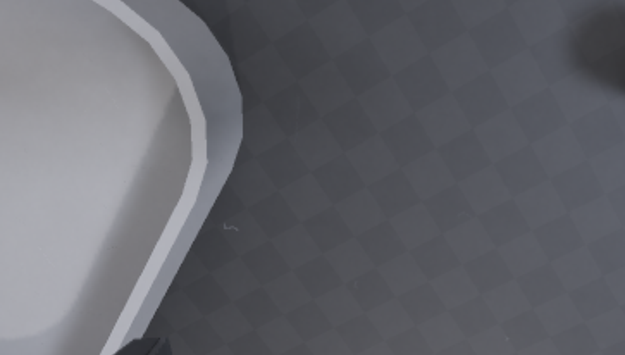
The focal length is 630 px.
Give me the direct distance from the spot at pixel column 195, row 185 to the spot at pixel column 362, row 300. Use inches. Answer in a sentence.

They're about 2.6 in apart.

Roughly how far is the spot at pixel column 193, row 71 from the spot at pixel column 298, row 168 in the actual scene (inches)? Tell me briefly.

1.7 in or so.

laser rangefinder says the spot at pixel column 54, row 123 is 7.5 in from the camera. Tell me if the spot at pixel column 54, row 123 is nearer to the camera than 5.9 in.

No

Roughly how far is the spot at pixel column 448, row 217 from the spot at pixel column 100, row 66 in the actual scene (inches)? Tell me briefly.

4 in

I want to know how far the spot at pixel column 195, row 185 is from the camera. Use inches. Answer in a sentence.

It's 6.4 in away.

